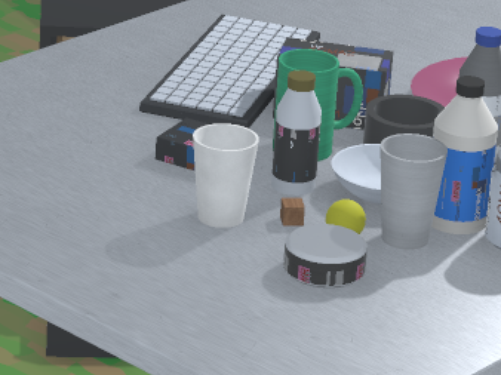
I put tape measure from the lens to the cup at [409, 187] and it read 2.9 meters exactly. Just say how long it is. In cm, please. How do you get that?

Depth = 290.0 cm (your figure)
Endpoints: (414, 134), (414, 248)
Size in the image = 248 - 134 = 114 px
Focal length ≈ 2600 px
Actual size = depth × size in the image / focal length = 290.0 × 114 / 2600 = 12.7 cm
